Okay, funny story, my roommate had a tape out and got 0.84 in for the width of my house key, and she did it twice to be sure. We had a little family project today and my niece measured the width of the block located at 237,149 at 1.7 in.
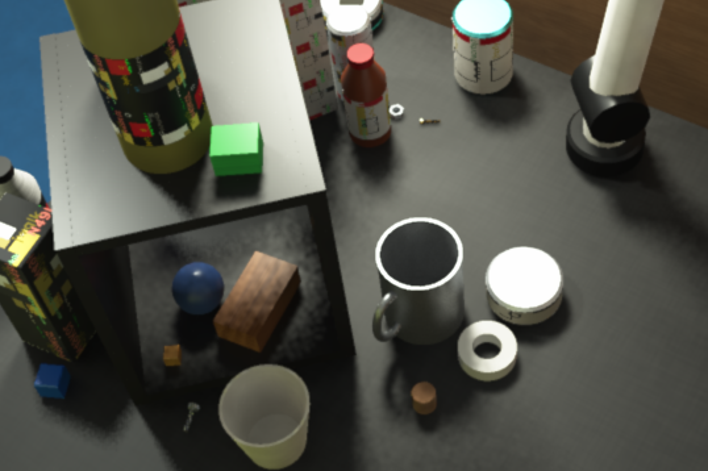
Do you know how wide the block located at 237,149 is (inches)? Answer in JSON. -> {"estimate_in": 1.7}
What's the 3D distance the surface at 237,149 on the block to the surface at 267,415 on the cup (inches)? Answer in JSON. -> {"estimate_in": 12.2}
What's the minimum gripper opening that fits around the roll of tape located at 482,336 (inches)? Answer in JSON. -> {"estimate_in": 2.2}
